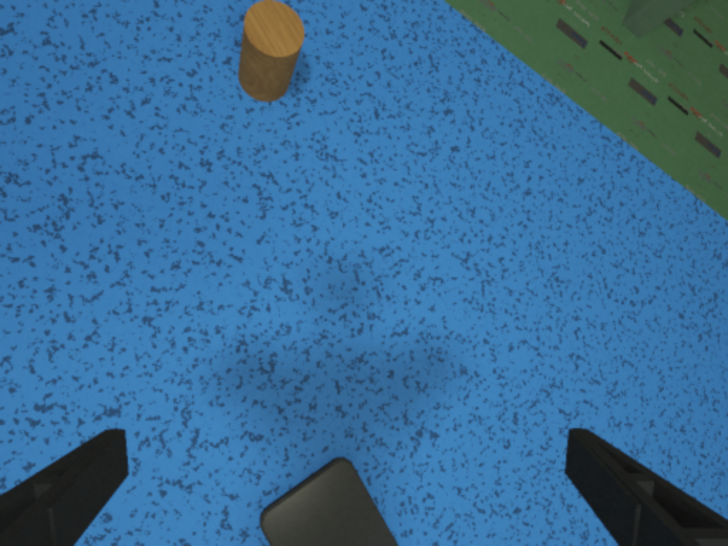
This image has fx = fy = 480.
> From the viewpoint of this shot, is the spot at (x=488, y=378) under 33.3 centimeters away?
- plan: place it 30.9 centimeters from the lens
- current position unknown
no
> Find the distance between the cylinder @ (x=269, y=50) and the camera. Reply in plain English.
The cylinder @ (x=269, y=50) is at a depth of 30.6 centimeters.
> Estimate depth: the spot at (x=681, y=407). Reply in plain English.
The depth of the spot at (x=681, y=407) is 45.8 centimeters.
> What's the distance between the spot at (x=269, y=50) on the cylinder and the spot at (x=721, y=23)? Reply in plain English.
In the real scene, the spot at (x=269, y=50) on the cylinder and the spot at (x=721, y=23) are separated by 219.3 centimeters, point to point.
